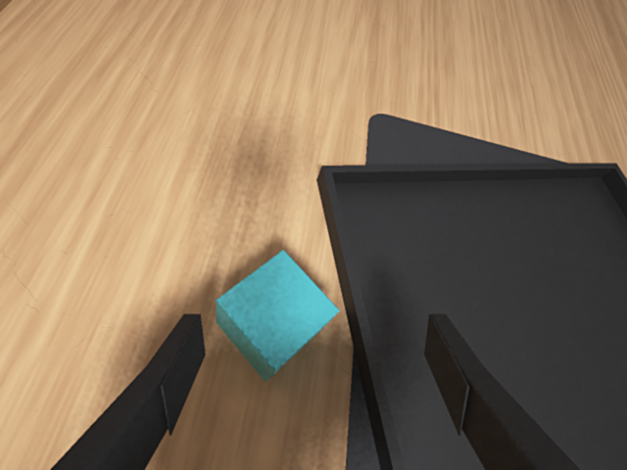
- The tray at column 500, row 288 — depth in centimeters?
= 25.8
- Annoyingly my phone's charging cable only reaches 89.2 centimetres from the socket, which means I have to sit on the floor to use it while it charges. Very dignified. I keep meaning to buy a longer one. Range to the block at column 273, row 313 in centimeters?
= 17.6
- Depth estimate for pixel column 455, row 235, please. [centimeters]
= 27.1
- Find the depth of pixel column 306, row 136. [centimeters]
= 28.9
